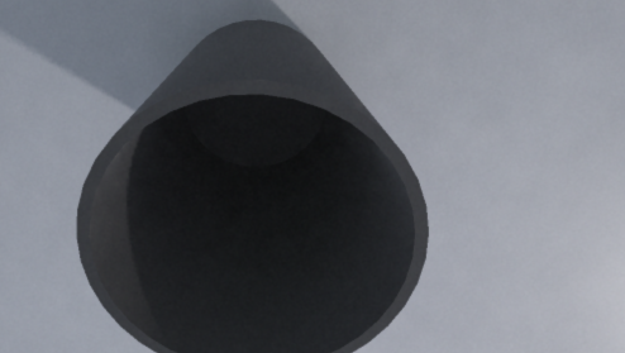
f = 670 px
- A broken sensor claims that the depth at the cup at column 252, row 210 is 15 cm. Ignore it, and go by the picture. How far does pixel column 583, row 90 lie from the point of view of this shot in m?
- 0.241 metres
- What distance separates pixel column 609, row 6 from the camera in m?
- 0.228 metres
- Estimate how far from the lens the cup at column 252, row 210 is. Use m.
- 0.22 metres
